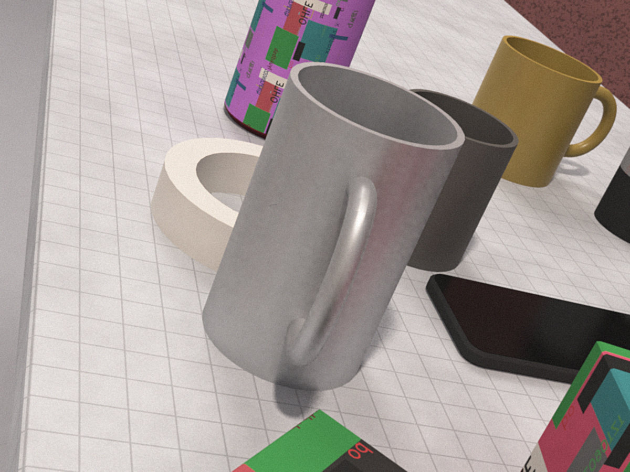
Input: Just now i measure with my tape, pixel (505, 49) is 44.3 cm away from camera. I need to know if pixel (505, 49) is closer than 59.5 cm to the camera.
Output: yes
